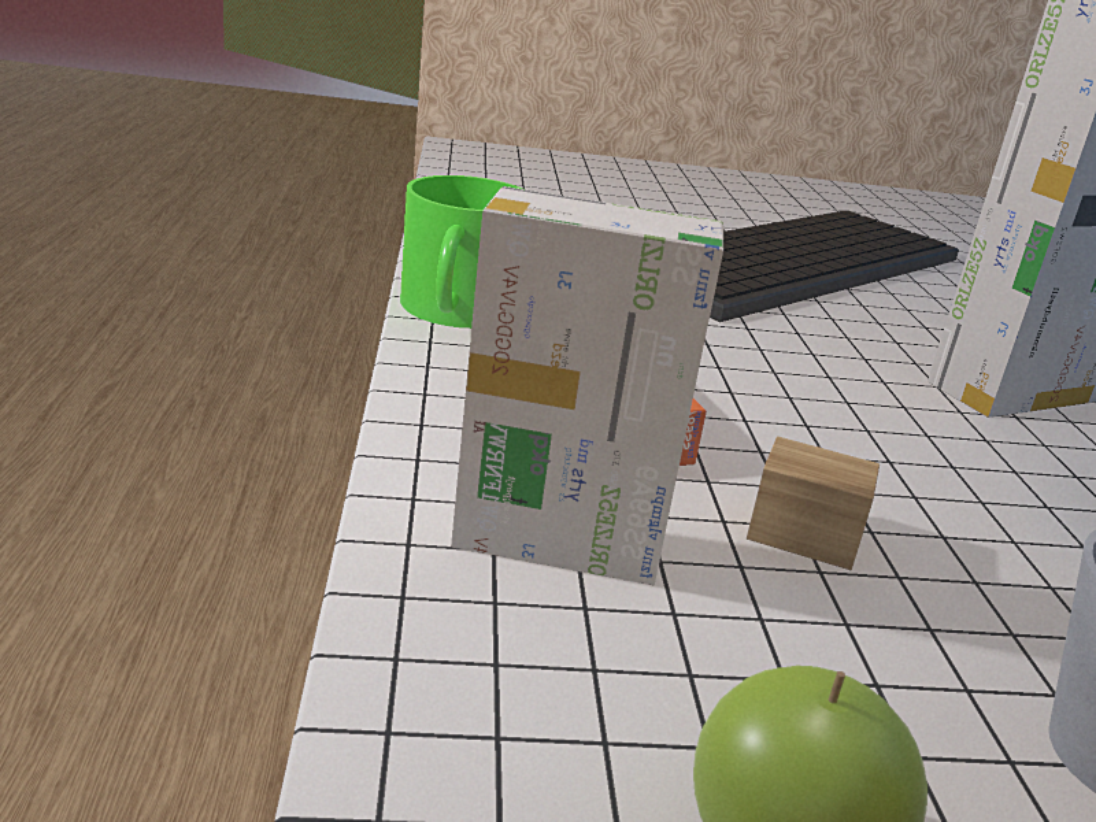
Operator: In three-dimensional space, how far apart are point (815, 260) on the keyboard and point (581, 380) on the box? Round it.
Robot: about 52 centimeters
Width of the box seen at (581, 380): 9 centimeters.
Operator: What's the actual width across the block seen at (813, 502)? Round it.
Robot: about 5 centimeters
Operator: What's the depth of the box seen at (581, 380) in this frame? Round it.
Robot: about 41 centimeters
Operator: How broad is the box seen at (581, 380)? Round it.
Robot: 9 centimeters
